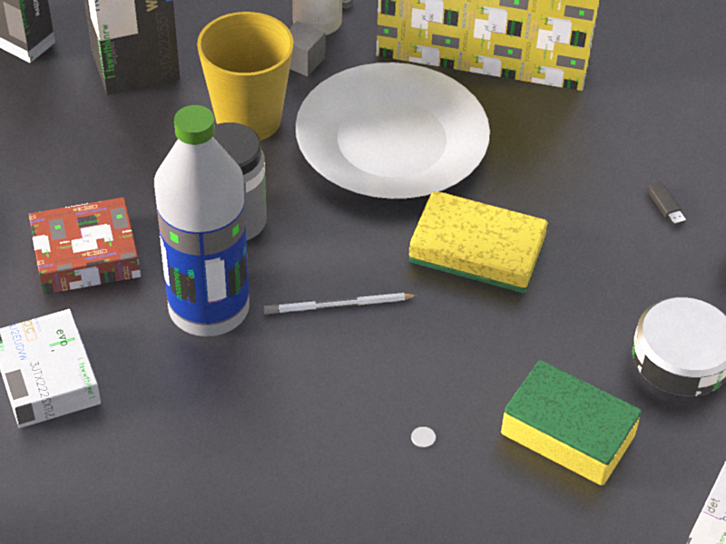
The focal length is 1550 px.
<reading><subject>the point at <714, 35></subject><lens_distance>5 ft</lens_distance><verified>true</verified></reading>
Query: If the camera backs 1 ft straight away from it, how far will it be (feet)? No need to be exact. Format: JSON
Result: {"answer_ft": 6}
